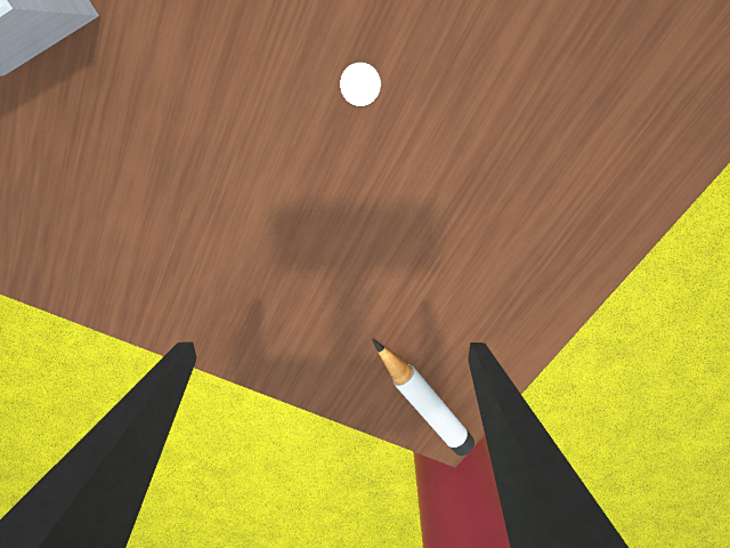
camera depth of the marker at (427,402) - 27.5 centimetres
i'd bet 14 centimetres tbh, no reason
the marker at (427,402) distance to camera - 27.5 centimetres
